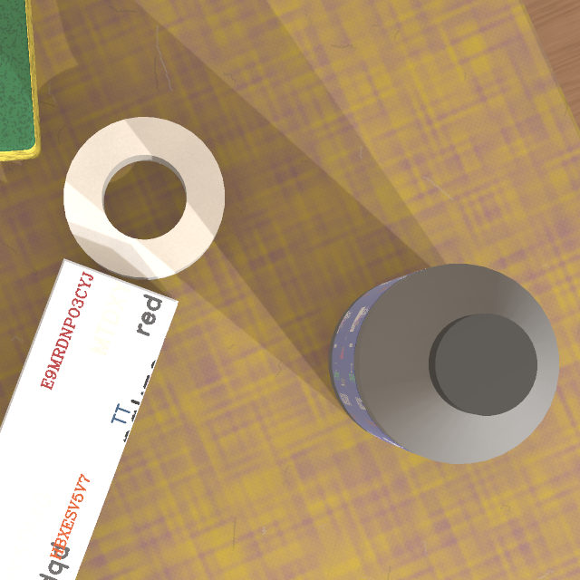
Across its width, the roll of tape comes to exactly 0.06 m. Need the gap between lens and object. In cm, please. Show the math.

Physical span = 6.0 cm (your figure)
Edges: (63, 198), (224, 198)
Apparent span = 224 - 63 = 161 px
Focal length ~ 1650 px
Depth = focal length * physical span / apparent span = 1650 * 6.0 / 161 = 61.5 cm
